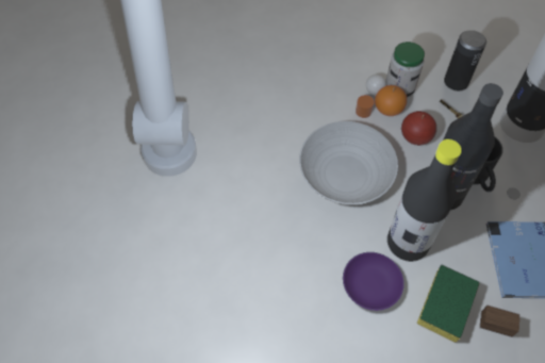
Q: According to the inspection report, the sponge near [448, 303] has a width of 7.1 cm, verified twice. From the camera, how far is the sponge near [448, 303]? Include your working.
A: Actual size = 7.1 cm (given)
Endpoints: (427, 295), (469, 311)
Apparent size = √((469 − 427)² + (311 − 295)²) = 45 px
Focal length ≈ 580 px
Distance = focal length × actual size / apparent size = 580 × 7.1 / 45 = 91.5 cm
